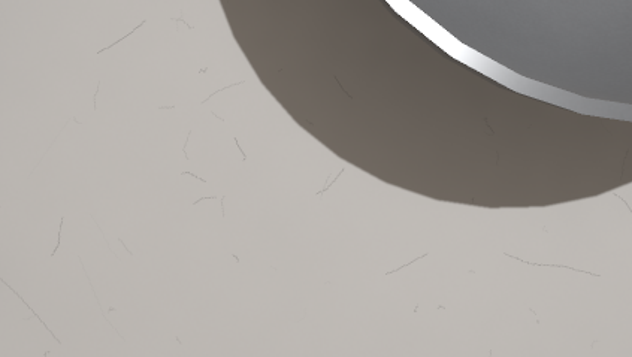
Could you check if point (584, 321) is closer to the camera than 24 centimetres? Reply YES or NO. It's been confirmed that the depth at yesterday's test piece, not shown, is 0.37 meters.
YES.

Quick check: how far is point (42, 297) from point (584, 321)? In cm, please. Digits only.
13.3

